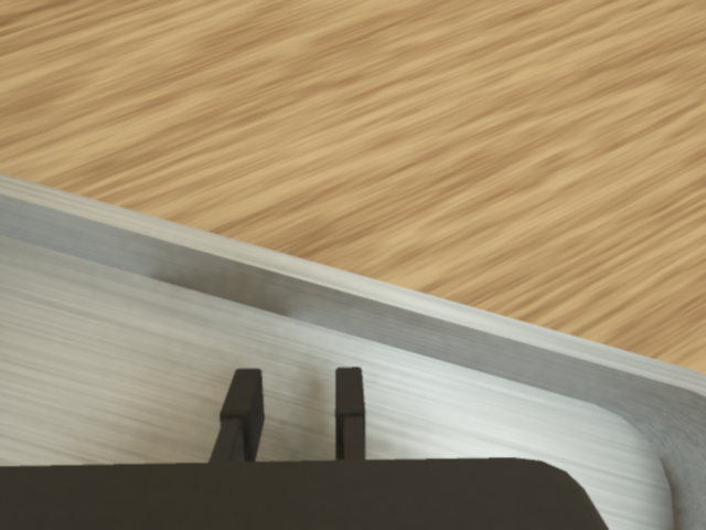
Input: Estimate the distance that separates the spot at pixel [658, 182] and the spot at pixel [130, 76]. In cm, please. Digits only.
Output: 19.7
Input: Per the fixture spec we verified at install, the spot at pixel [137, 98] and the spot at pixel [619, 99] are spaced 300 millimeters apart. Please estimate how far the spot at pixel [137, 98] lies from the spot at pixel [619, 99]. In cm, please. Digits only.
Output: 30
